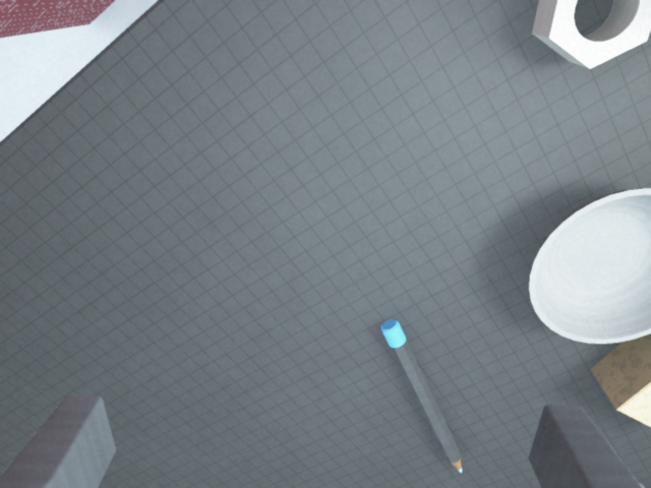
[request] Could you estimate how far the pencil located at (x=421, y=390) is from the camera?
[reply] 298 millimetres.
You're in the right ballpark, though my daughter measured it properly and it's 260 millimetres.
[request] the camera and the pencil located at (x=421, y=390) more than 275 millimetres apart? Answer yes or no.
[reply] No.
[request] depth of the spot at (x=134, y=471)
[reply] 315 millimetres.
